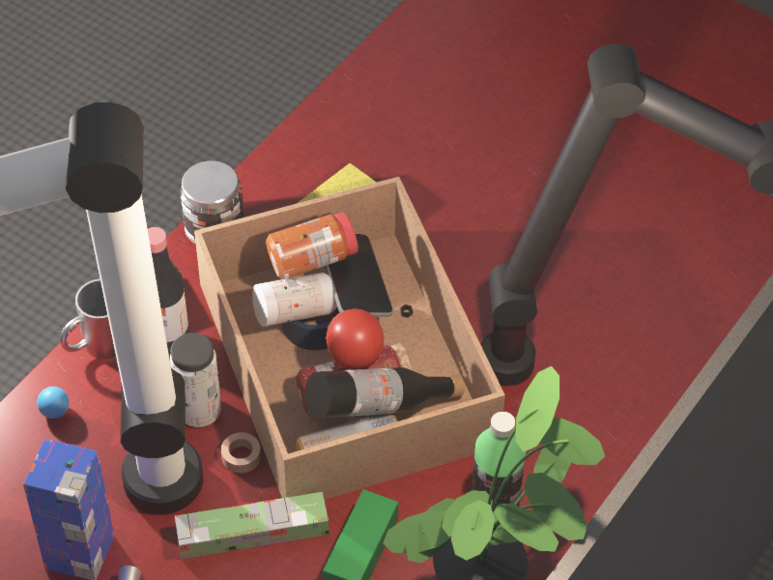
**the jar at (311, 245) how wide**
~0.06 m.

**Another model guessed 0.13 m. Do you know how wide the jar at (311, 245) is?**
~0.06 m.

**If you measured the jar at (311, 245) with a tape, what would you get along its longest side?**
~0.12 m.

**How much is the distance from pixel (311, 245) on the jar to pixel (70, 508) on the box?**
~0.52 m.

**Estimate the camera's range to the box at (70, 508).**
~2.35 m.

